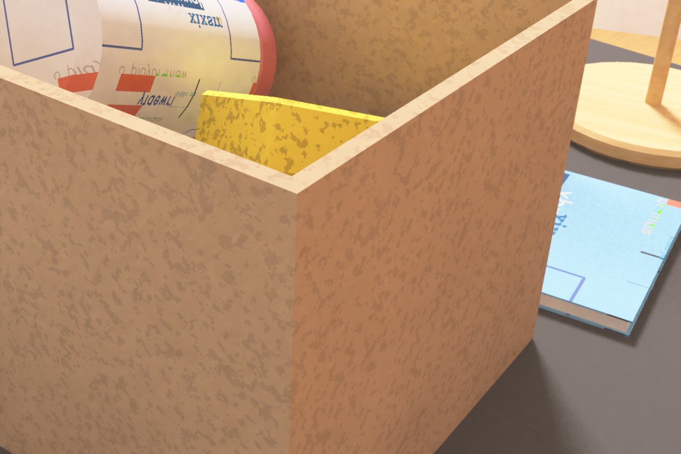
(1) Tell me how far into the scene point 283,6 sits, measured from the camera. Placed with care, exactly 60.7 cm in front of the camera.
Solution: 60.7 cm
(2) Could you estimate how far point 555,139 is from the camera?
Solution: 52 cm
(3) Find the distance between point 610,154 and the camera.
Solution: 82.4 cm
